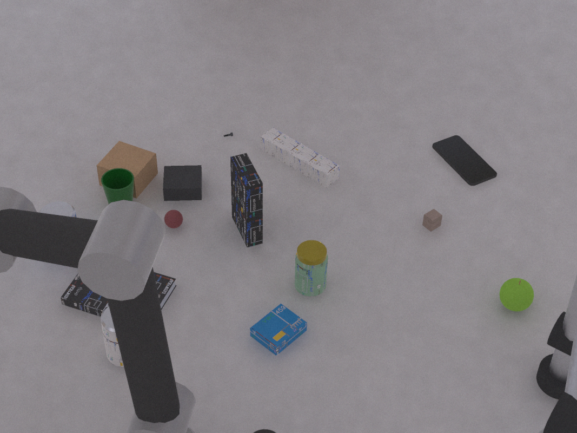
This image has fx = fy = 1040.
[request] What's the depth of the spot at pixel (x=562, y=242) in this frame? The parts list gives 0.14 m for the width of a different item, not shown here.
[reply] The distance between the lens and the spot at pixel (x=562, y=242) is 2.21 m.
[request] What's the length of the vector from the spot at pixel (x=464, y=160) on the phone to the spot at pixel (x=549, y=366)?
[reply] The vector from the spot at pixel (x=464, y=160) on the phone to the spot at pixel (x=549, y=366) has a length of 0.61 m.
